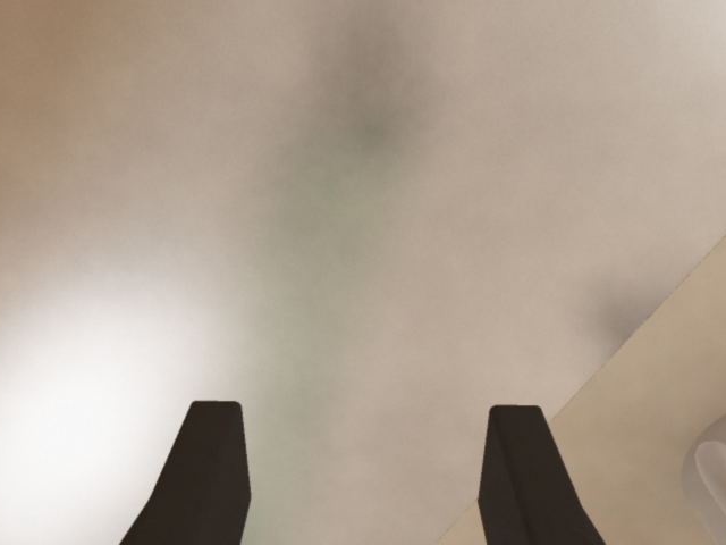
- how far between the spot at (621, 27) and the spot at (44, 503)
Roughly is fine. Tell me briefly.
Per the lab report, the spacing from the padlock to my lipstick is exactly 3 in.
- The distance from the spot at (621, 27) to the spot at (44, 503) is 12 in.
